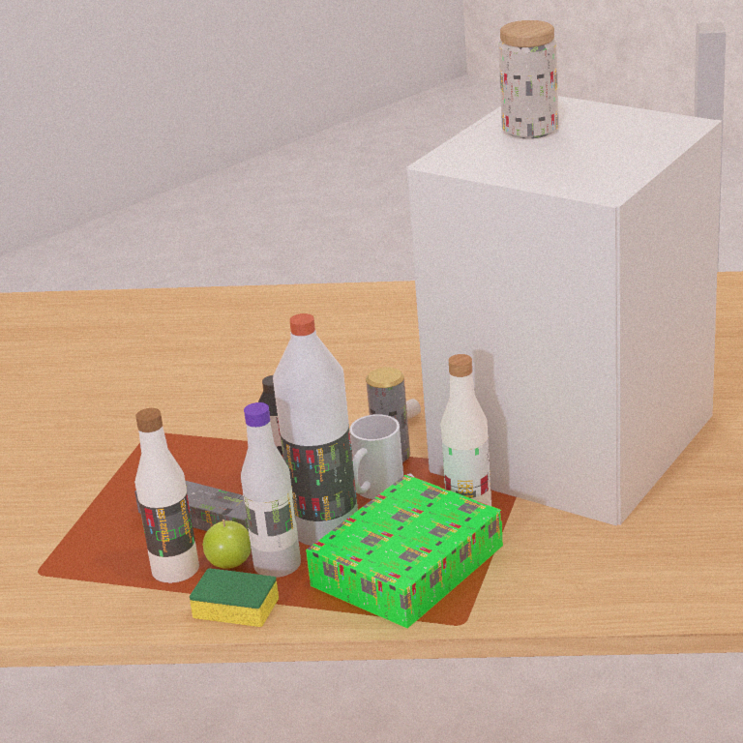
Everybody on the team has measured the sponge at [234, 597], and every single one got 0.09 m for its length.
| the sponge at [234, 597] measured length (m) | 0.09 |
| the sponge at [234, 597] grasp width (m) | 0.06 |
